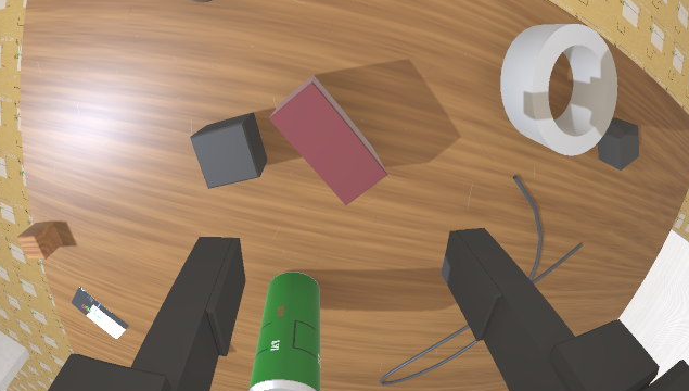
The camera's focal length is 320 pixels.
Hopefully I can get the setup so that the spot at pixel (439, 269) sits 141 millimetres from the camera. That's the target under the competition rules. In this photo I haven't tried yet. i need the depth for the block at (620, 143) 246 millimetres
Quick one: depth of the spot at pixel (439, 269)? 328 millimetres
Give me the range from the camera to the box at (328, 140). 194 millimetres
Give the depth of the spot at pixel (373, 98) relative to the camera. 249 millimetres
